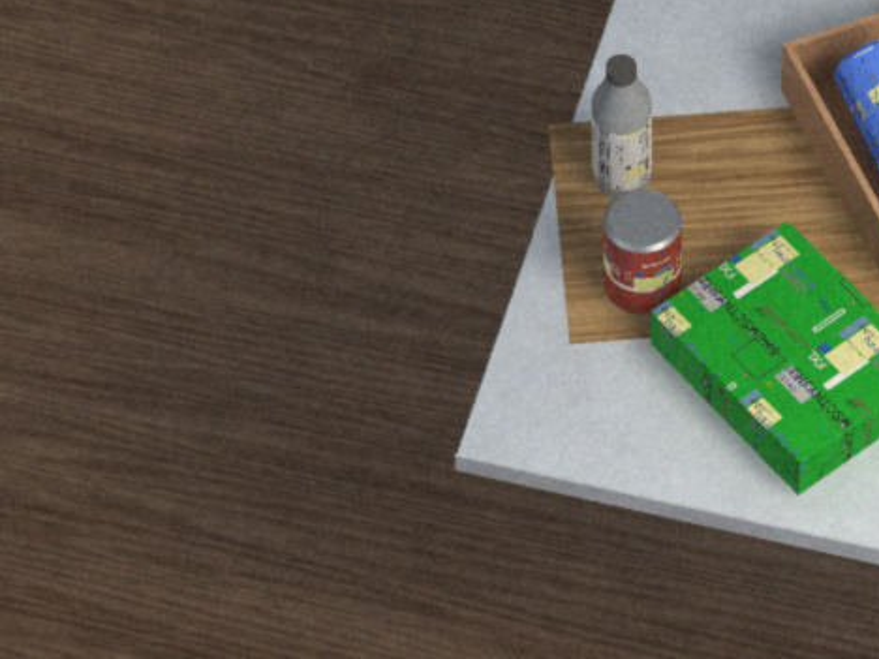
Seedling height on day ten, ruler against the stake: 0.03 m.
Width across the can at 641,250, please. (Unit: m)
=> 0.07 m, roughly.
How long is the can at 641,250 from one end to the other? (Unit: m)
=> It's about 0.12 m long.
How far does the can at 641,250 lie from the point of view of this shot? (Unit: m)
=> 3.71 m.
